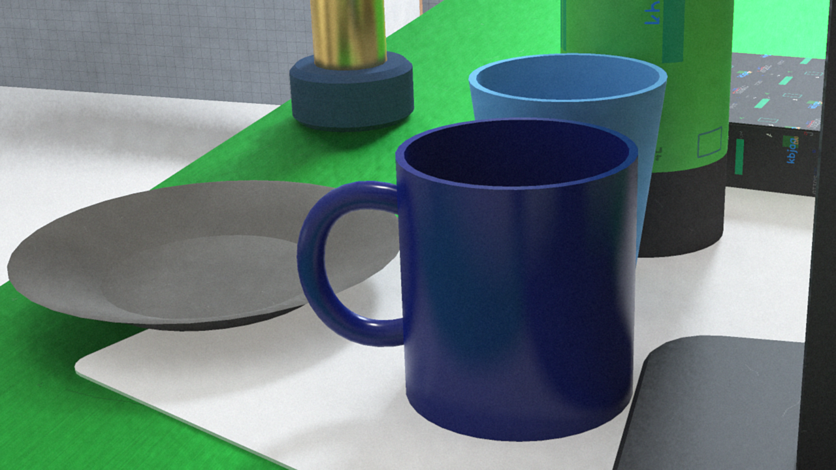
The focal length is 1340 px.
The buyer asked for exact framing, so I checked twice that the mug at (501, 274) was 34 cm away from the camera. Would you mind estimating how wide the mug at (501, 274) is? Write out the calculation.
Distance ≈ 34.0 cm (given)
Endpoints: (298, 274), (635, 282)
Size in the image = √((635 − 298)² + (282 − 274)²) = 337 px
Physical size = distance × size in the image ÷ focal length = 34.0 × 337 ÷ 1340 = 8.6 cm
